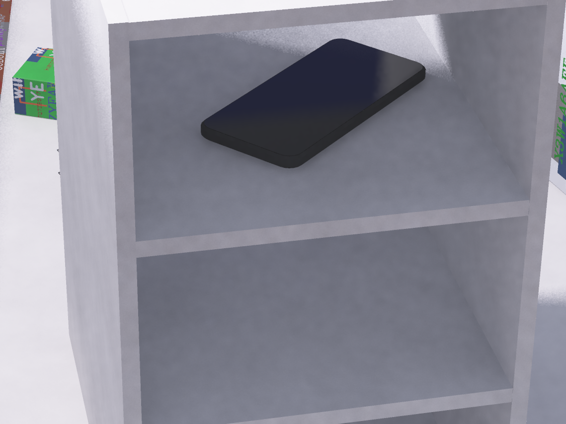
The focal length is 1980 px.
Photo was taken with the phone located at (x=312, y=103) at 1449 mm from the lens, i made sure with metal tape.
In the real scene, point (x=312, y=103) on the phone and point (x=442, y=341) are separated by 206 mm, point to point.
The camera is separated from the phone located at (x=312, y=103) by 1449 mm.
